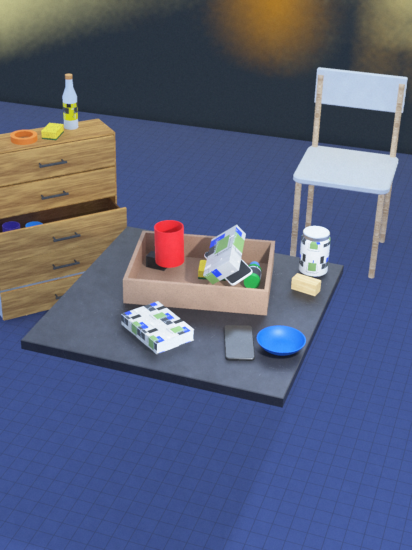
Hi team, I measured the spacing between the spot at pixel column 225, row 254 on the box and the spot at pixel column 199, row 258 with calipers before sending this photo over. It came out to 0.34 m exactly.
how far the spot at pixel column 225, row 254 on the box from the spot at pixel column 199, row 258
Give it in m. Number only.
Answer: 0.34
